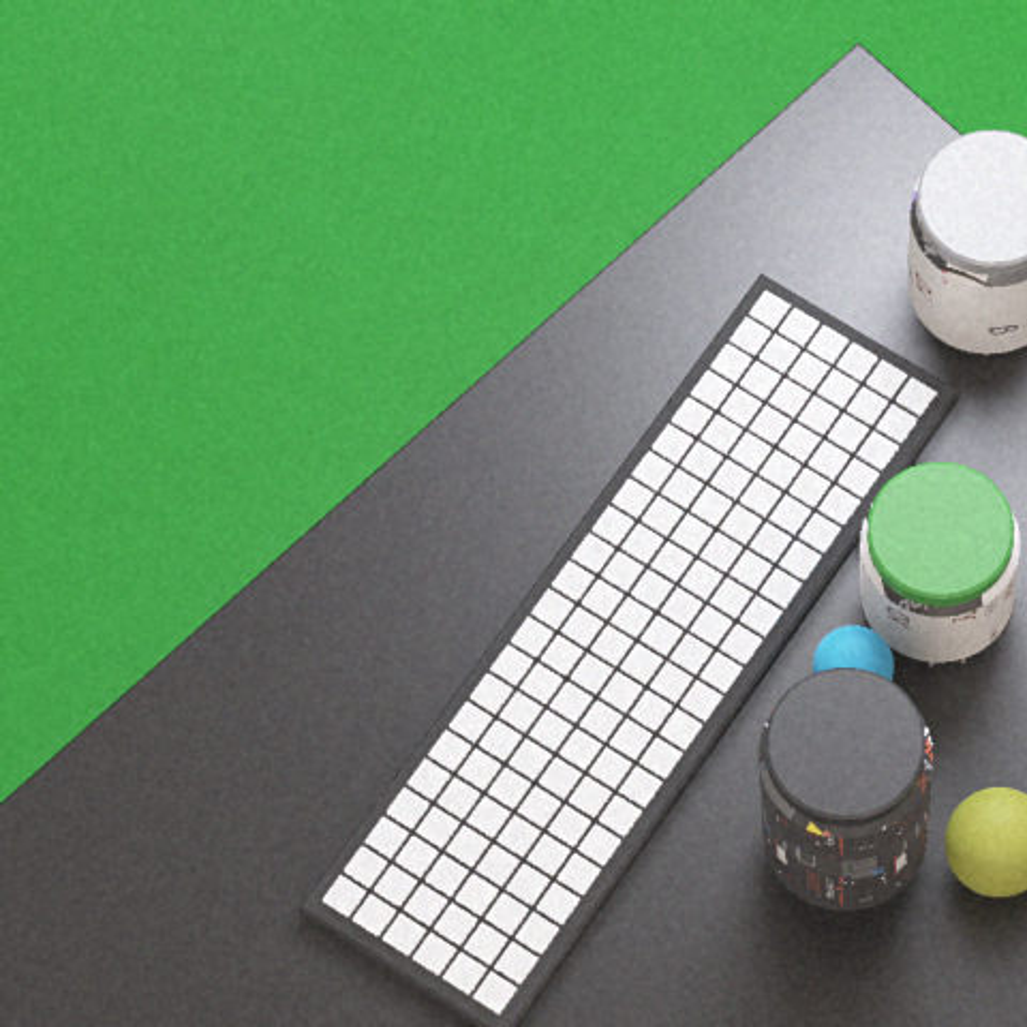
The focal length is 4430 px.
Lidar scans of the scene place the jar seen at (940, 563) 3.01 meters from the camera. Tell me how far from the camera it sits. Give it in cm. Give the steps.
Distance from the camera ≈ 301.0 cm (given)
No estimate is needed, so the answer is 301.0 cm.
